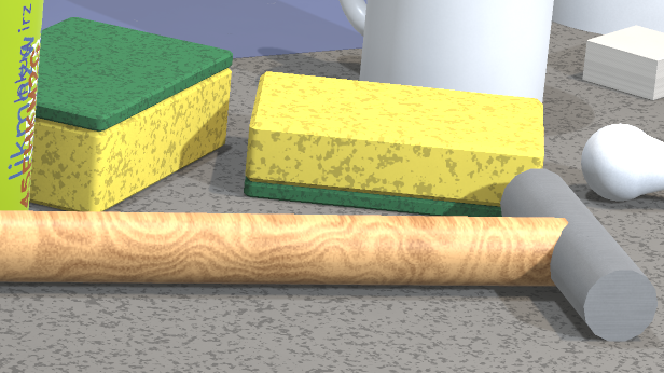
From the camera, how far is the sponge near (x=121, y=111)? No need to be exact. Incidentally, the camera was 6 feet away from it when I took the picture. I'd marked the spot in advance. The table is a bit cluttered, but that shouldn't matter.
Seen from the camera, the sponge near (x=121, y=111) lies at a depth of 6 feet.
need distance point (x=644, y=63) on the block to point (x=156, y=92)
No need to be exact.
A straight line from point (x=644, y=63) on the block to point (x=156, y=92) would be 1 foot long.
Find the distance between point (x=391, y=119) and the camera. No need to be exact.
Measured from the camera, point (x=391, y=119) is 6 feet away.
